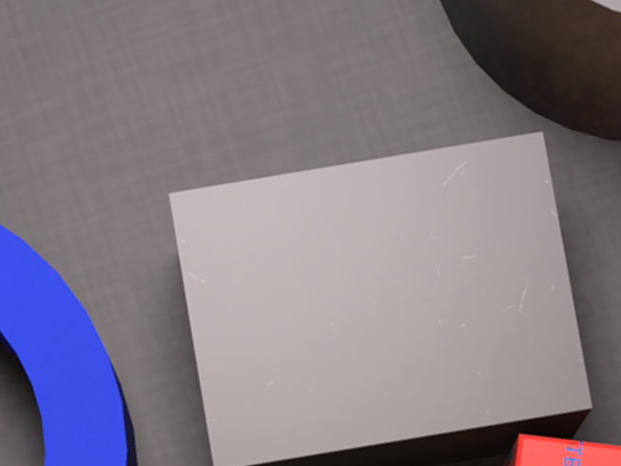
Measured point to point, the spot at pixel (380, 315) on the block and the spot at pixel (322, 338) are 0.5 in apart.
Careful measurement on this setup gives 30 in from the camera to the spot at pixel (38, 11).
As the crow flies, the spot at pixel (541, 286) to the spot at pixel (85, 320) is 3.4 in.
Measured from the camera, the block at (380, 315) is 27.1 in away.
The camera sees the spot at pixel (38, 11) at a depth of 30 in.
